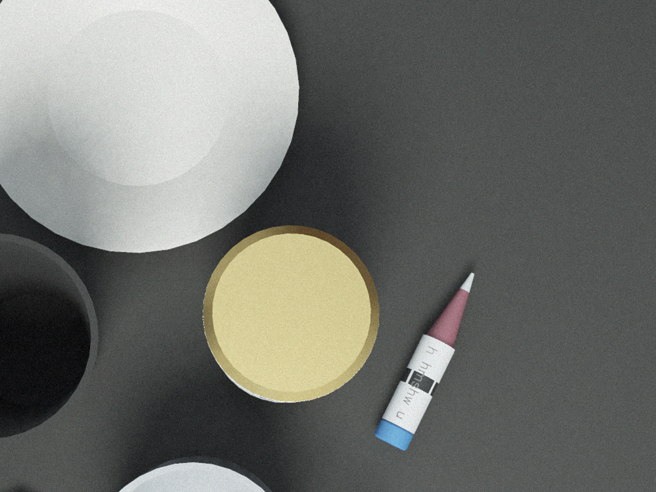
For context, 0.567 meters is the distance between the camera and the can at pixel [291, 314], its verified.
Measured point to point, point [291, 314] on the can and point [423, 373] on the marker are 0.117 meters apart.
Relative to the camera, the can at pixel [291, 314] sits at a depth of 0.567 meters.
